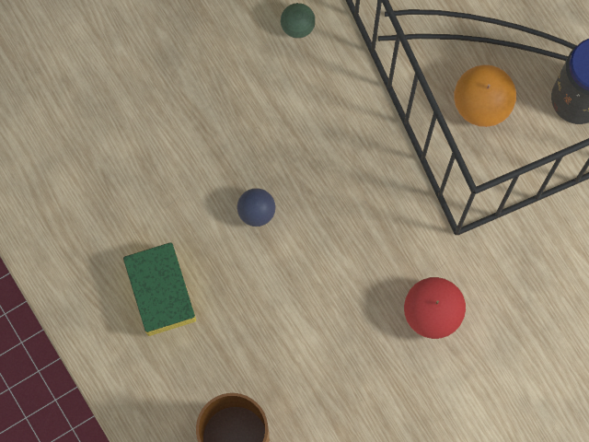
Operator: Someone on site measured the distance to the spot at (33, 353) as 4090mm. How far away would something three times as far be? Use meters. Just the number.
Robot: 12.27
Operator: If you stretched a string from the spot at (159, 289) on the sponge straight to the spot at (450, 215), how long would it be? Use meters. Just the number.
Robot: 0.46
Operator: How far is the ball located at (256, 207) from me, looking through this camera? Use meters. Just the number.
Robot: 2.79
